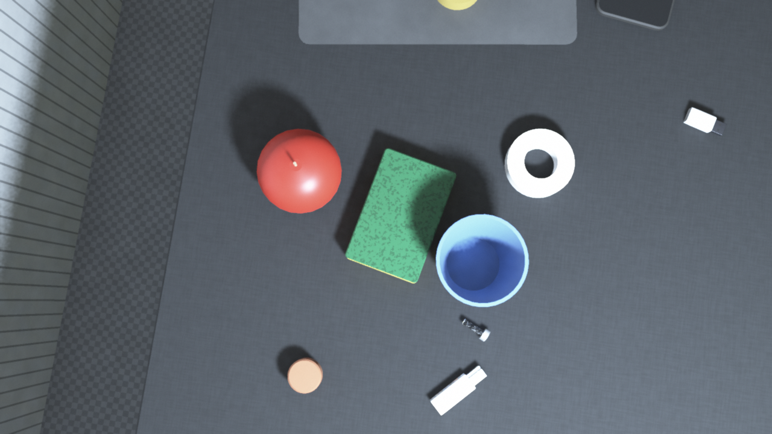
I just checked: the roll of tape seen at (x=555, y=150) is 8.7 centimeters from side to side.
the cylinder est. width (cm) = 4.2
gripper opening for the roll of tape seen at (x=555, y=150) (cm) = 8.7
